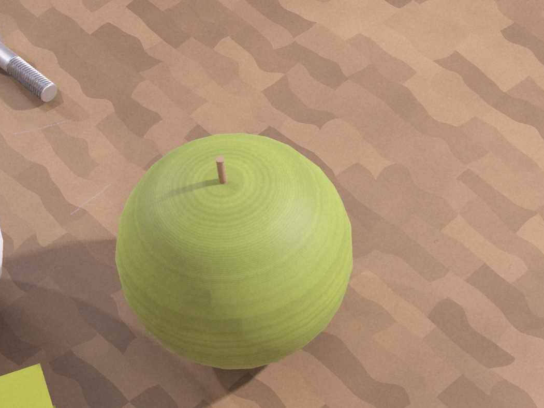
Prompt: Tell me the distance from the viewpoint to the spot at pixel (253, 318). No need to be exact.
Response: About 0.45 metres.

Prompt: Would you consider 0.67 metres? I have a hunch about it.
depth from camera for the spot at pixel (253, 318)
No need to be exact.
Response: About 0.45 metres.

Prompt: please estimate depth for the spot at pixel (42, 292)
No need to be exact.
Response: About 0.52 metres.

